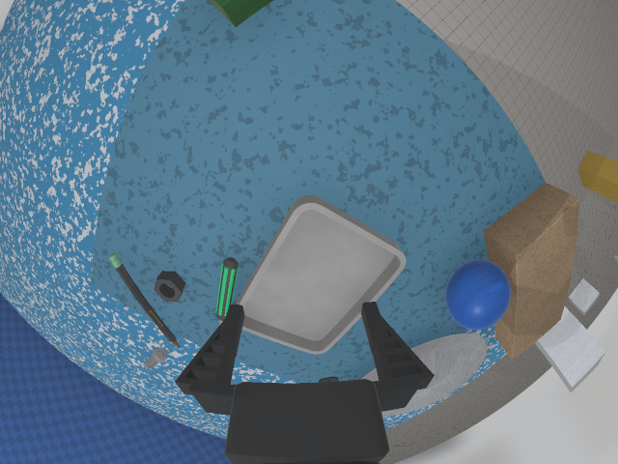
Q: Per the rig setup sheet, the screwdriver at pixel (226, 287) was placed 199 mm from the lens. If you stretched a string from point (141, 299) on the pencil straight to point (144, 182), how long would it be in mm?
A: ~122 mm
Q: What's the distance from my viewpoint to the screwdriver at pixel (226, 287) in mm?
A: 199 mm
